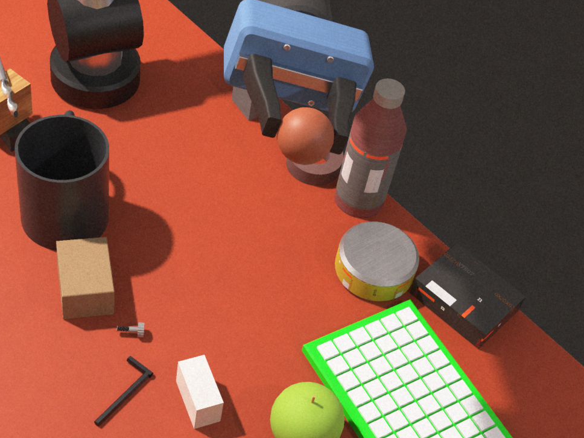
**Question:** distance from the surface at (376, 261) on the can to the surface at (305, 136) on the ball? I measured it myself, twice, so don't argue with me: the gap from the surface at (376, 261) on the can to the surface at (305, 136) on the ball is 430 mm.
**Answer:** 430 mm

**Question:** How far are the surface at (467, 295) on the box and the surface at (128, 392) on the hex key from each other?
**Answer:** 382 mm

